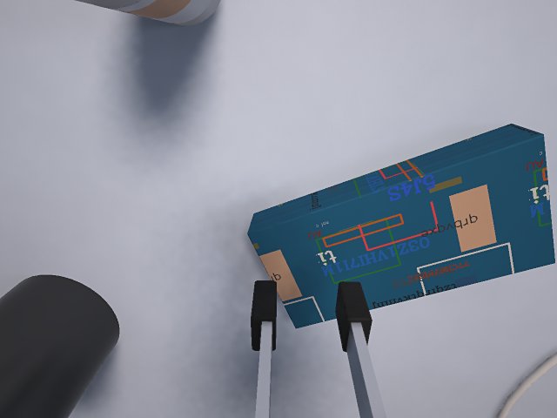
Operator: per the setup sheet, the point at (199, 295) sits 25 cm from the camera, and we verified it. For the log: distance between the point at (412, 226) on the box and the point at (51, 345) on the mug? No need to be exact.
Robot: It comes to 24 cm.
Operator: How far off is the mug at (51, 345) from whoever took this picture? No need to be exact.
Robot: 21 cm.
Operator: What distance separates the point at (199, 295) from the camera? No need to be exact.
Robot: No need to estimate: it's 25 cm.
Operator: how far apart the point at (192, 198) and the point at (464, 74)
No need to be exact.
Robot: I get 17 cm.
